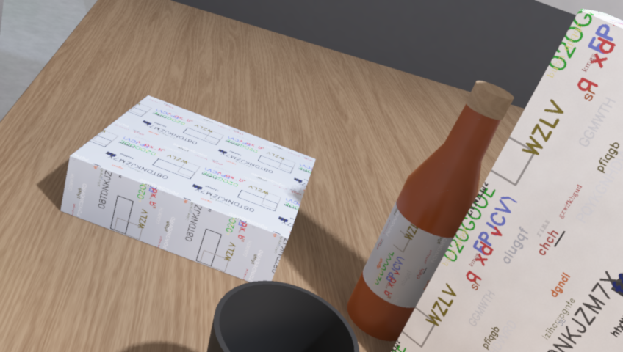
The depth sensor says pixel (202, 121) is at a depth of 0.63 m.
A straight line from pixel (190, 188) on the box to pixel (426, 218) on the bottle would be 0.2 m long.
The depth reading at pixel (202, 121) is 0.63 m.
